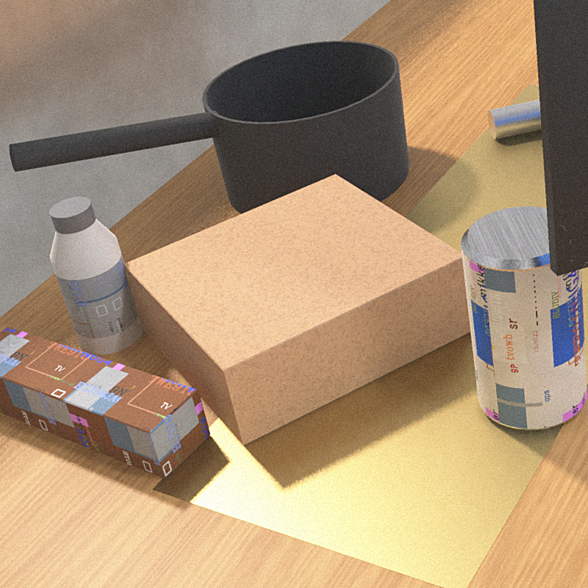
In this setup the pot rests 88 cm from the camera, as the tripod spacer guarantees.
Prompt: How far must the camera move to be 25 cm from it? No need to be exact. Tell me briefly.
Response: It works out to 63 cm.

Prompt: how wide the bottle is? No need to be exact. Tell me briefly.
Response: 5 cm wide.

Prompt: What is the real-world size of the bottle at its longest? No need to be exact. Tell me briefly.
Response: It's 12 cm long.

